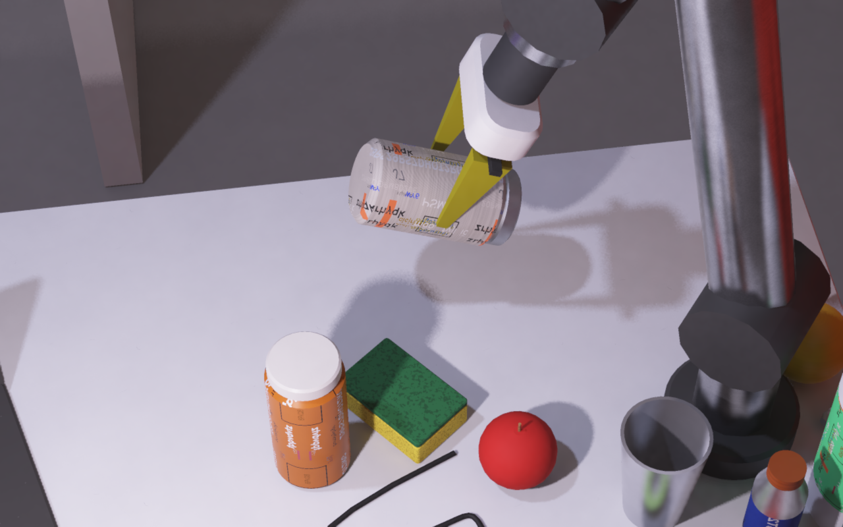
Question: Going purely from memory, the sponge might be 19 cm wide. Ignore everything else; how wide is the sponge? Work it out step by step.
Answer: Distance ≈ 154.3 cm
Edge pixels: (377, 432), (428, 369)
Size in pixels = sqrt((428 - 377)^2 + (432 - 369)^2) = 81 px
Focal length ≈ 1770 px
Physical size = distance * size in pixels / focal length = 154.3 * 81 / 1770 = 7.1 cm
